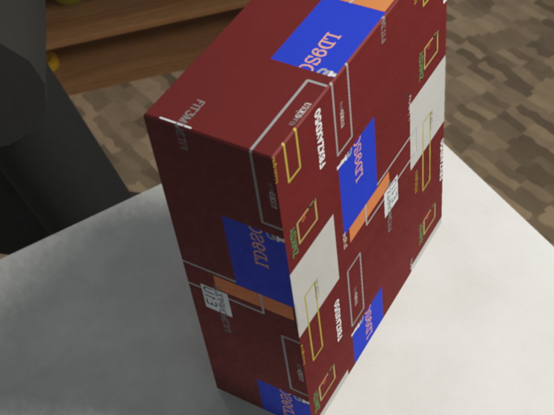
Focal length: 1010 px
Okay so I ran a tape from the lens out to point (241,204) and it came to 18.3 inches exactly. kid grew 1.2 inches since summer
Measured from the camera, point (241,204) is 18.3 inches away.
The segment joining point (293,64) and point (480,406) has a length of 9.8 inches.
